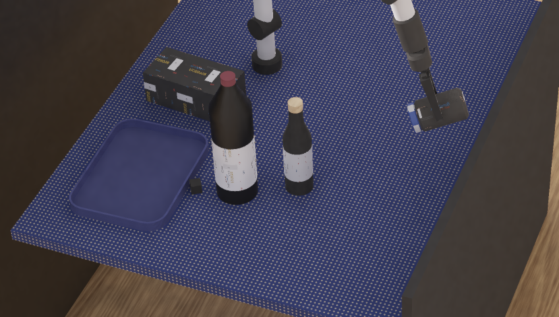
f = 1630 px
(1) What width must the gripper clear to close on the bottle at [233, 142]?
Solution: Approximately 0.3 ft.
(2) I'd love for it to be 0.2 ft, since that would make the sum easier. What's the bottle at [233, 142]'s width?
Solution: Approximately 0.3 ft.
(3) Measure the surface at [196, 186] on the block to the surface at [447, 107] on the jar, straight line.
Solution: Approximately 1.8 ft.
